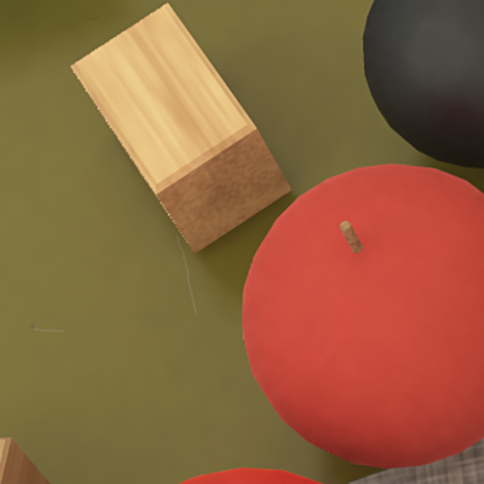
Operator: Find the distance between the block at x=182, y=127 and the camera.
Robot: 715mm
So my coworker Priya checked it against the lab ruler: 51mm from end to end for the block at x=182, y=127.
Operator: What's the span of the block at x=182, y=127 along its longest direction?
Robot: 51mm
